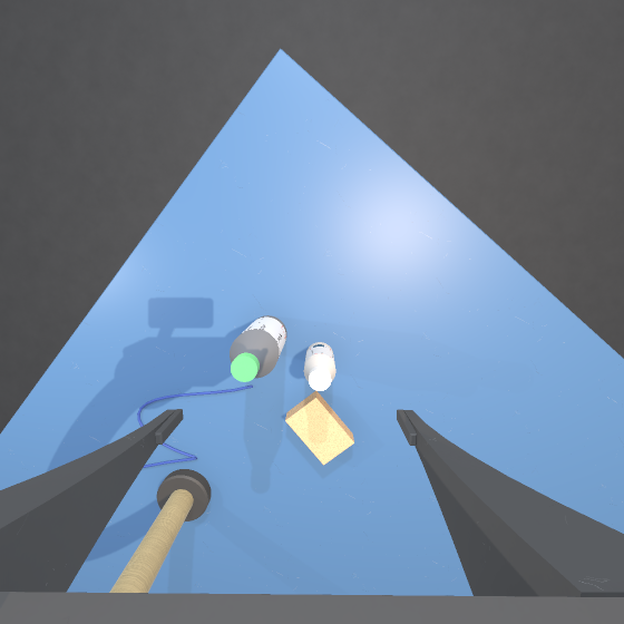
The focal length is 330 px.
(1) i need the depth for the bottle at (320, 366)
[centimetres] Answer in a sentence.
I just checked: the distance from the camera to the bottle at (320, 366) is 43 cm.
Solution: That's 43 cm.
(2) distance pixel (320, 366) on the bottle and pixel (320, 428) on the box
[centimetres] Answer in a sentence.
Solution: I get 13.9 cm.
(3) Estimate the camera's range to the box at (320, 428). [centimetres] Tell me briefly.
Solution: Depth: 51.3 cm.
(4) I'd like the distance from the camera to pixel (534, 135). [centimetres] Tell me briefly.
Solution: 103.2 cm.
